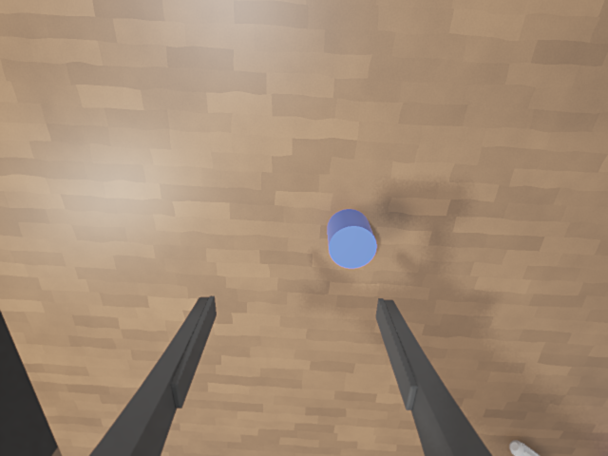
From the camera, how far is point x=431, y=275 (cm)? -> About 26.4 cm
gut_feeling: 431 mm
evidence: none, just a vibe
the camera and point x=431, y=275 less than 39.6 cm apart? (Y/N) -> Y
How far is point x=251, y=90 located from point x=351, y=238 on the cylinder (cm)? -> About 11.8 cm
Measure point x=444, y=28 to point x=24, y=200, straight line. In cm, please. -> About 32.2 cm
